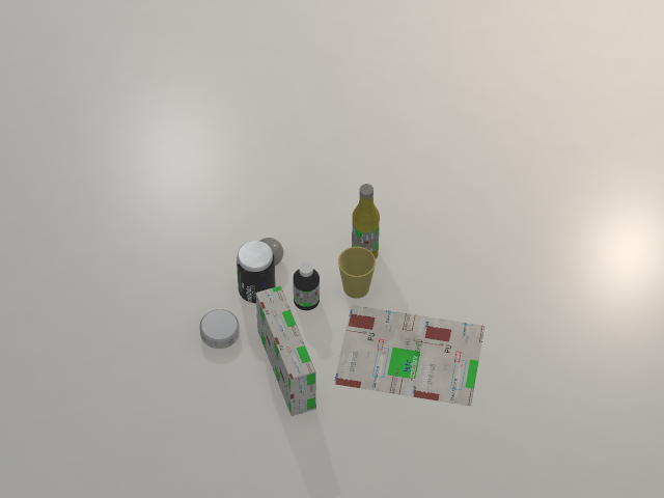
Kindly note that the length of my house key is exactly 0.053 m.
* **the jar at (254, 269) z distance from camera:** 4.3 m
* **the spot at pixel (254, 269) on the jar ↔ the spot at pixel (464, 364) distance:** 0.5 m
